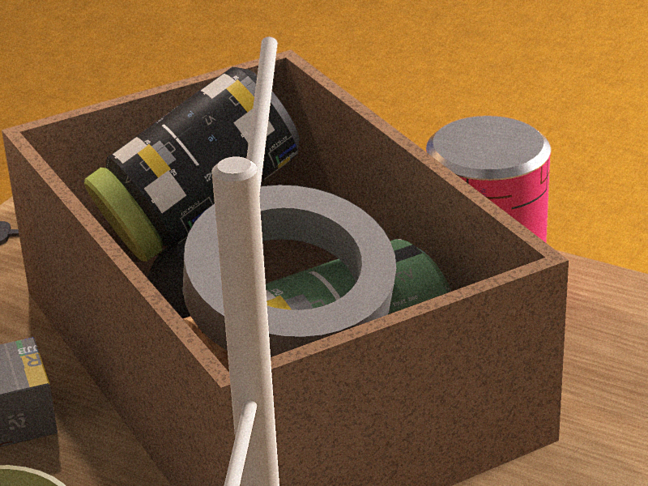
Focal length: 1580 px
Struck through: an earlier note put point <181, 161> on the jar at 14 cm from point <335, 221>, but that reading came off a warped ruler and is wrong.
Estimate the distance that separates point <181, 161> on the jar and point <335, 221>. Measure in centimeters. I'd say 10.6 cm.
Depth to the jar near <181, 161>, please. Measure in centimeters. Maybe 90.3 cm.
